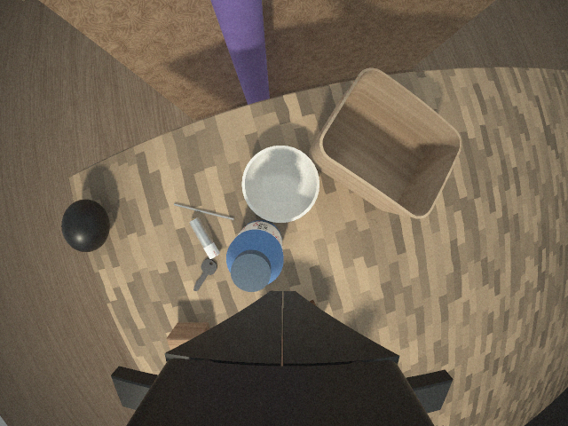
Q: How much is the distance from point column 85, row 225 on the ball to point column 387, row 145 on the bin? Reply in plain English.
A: It's about 0.37 metres.
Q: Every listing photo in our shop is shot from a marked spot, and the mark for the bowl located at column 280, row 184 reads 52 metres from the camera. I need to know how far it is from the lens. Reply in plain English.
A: Roughly 0.307 metres. The 52 metres figure must have the wrong number or unit.
